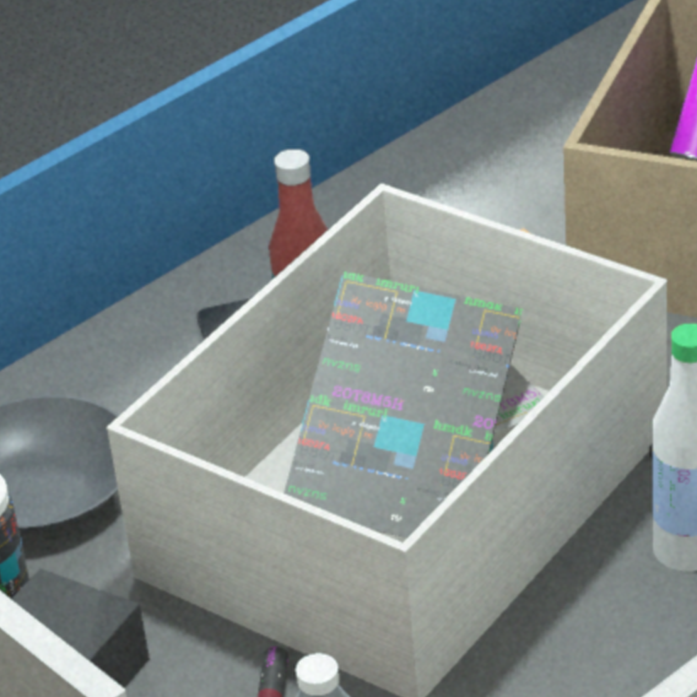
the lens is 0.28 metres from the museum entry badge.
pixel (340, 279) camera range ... 2.42 metres
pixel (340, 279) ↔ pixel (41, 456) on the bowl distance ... 0.32 metres
